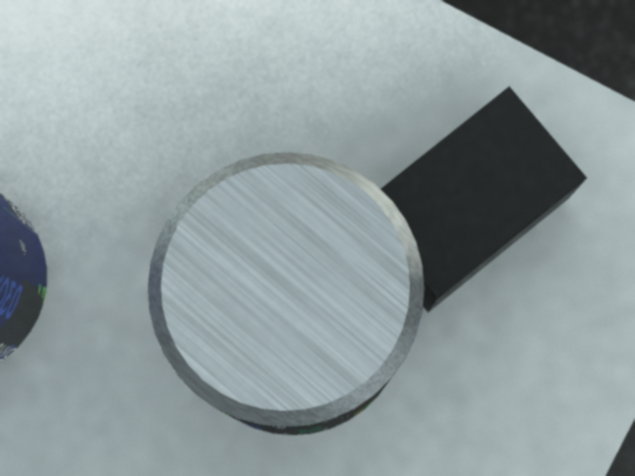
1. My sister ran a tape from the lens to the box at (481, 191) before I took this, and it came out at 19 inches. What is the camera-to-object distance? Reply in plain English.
The box at (481, 191) sits 19 inches from the camera.
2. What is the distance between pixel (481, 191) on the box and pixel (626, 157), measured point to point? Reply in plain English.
The distance from pixel (481, 191) on the box to pixel (626, 157) is 2.8 inches.
